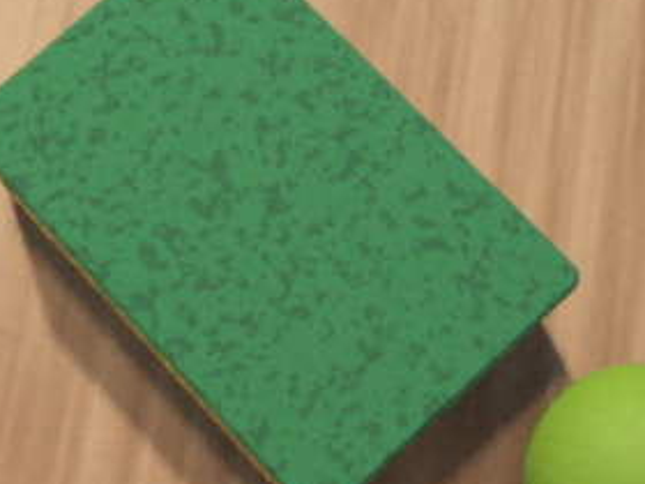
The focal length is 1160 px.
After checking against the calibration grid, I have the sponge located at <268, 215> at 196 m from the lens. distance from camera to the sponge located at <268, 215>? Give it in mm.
Roughly 196 mm. The 196 m figure must have the wrong number or unit.
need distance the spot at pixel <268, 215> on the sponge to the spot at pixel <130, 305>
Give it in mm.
Somewhere around 28 mm.
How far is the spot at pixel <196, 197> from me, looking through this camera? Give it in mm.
Roughly 196 mm from the viewpoint.
